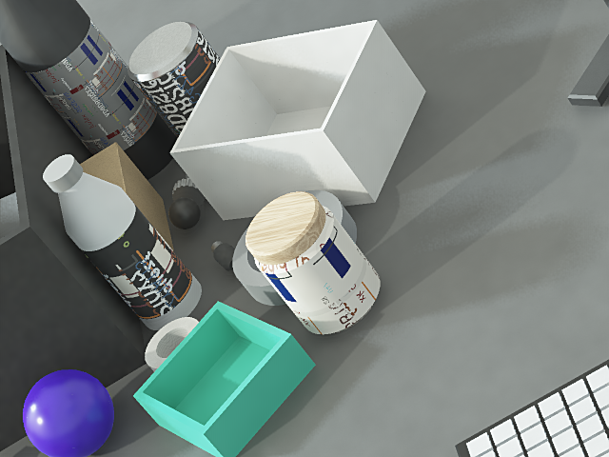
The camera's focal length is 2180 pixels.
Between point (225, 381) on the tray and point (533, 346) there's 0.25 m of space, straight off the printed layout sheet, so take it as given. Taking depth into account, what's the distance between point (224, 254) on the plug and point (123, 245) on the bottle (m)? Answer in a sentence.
I get 0.09 m.

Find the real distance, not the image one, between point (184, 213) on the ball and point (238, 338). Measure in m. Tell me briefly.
Straight line: 0.16 m.

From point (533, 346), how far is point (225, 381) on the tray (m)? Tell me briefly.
0.25 m

